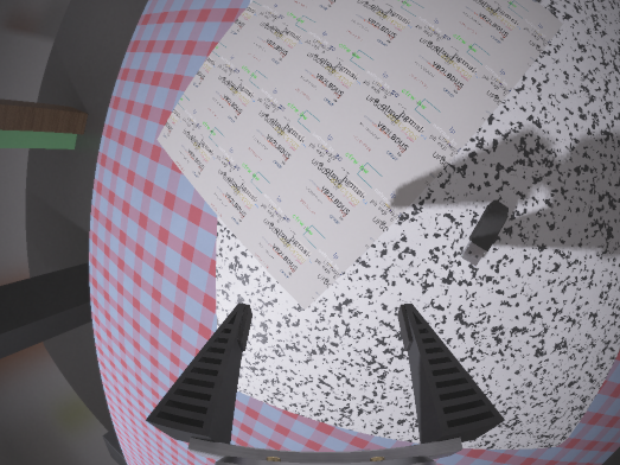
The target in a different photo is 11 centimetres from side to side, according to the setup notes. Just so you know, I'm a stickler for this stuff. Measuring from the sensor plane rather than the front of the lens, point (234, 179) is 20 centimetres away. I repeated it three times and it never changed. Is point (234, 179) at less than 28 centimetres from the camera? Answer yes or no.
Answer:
Yes.
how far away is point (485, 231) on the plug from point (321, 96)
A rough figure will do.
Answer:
13 centimetres.
